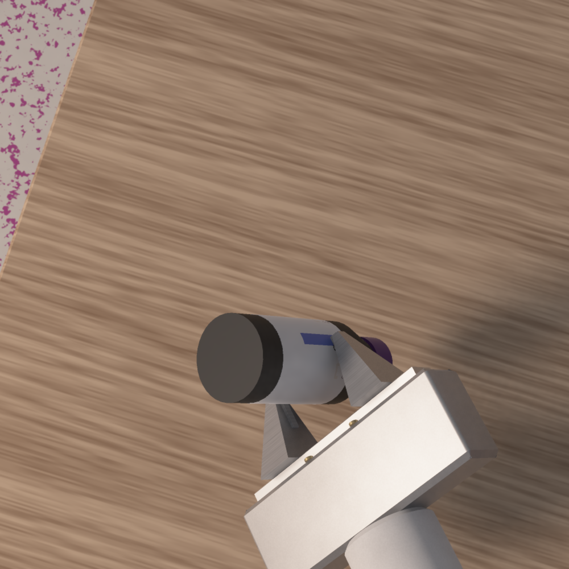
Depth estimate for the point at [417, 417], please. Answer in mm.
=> About 701 mm
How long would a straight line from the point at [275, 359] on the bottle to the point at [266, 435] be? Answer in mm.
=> About 67 mm
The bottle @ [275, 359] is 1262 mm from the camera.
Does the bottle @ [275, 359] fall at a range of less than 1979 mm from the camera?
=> Yes
